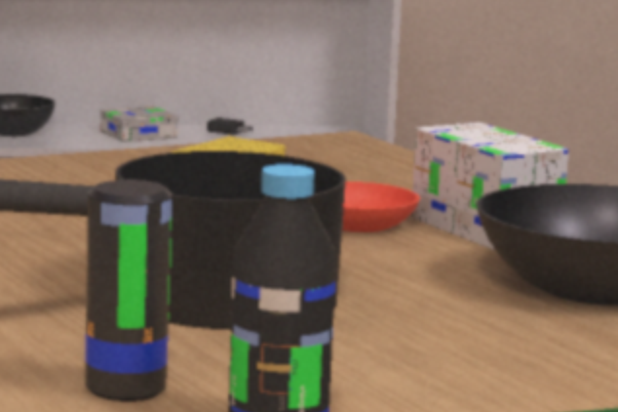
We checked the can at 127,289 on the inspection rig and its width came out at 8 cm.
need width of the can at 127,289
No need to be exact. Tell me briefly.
8 cm, going by the figure you gave.

